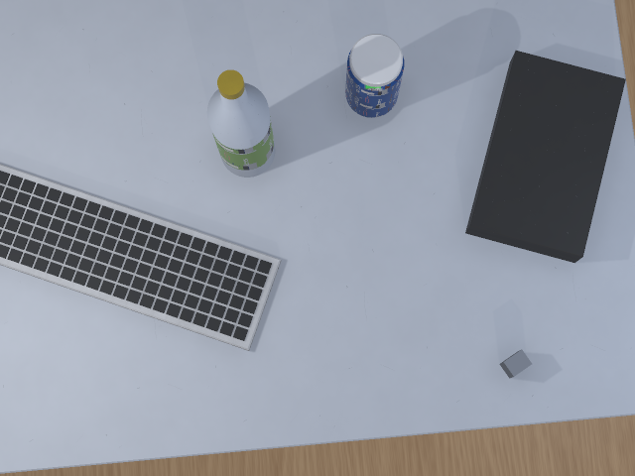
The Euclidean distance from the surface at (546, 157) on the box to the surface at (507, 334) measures 0.8 feet.
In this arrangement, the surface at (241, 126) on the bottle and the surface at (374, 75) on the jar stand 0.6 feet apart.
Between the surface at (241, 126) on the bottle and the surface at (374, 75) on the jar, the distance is 0.6 feet.
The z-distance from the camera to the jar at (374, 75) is 4.5 feet.
